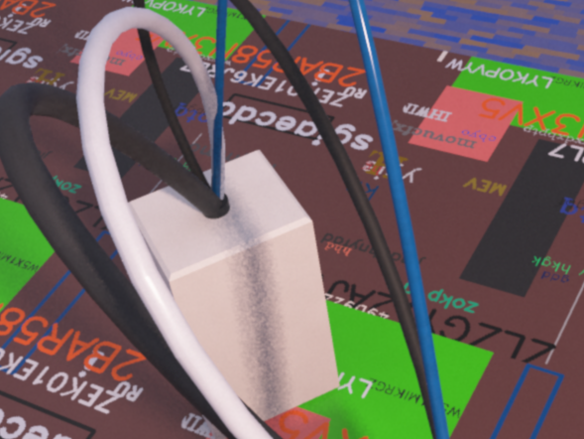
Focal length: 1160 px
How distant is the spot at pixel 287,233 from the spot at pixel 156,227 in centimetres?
5.9
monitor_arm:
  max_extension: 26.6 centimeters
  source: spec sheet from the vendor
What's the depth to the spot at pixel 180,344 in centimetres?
24.9
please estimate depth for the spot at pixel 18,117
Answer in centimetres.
31.5
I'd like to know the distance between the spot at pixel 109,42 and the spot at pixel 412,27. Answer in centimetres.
203
